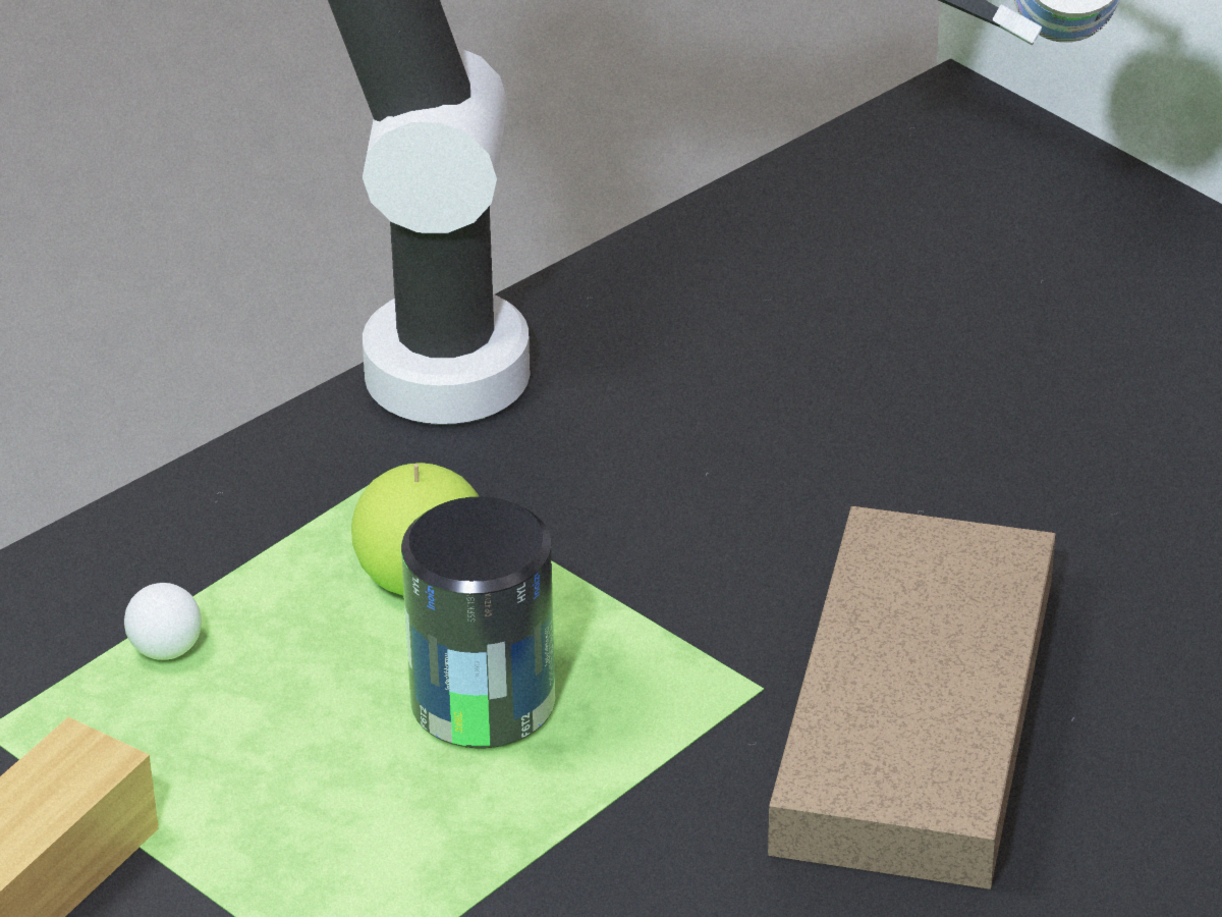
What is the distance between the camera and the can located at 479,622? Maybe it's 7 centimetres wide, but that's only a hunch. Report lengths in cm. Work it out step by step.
Actual size: about 7.3 cm
Edge pixels: (405, 624), (552, 620)
Size in the image = sqrt((552 - 405)^2 + (624 - 620)^2) = 147 px
Focal length: about 3510 px
Depth = focal length * actual size / size in the image = 3510 * 7.3 / 147 = 174.3 cm
